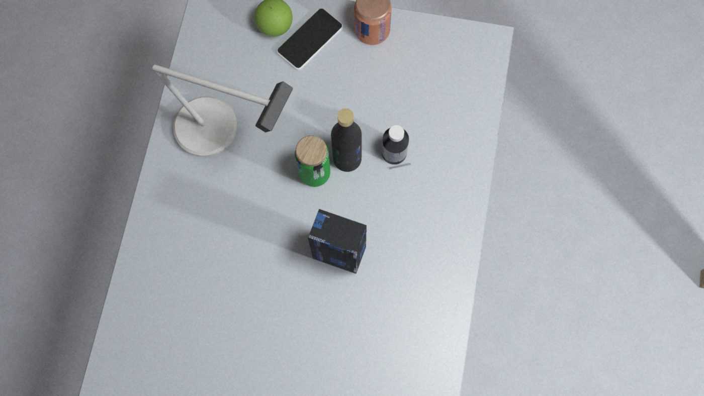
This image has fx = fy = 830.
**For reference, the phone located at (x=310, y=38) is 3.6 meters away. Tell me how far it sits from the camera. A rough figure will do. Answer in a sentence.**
No need to estimate: it's 3.6 meters.

